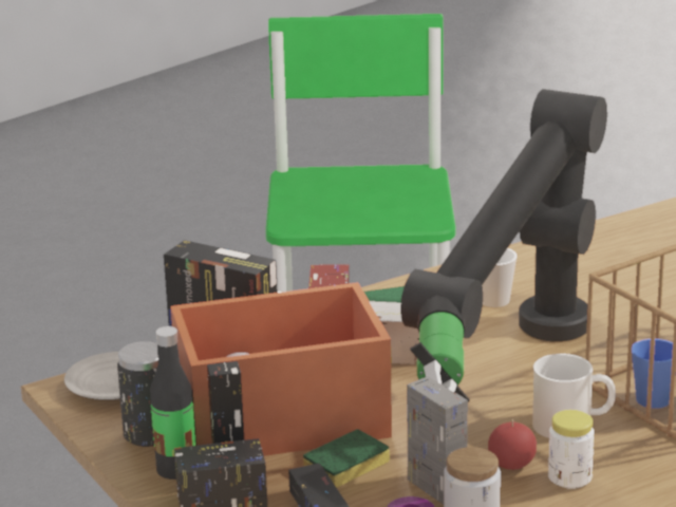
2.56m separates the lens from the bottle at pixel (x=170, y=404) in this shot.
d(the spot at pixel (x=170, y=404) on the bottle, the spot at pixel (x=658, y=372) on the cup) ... 0.76m
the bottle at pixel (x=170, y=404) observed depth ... 2.56m
